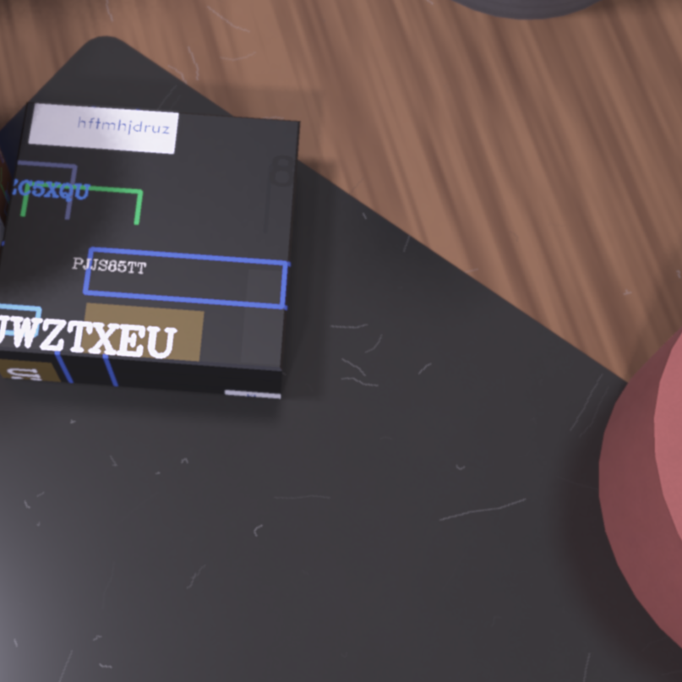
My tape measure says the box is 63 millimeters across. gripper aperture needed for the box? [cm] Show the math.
Physical size = 6.3 cm (your figure)
No estimate is needed, so the answer is 6.3 cm.
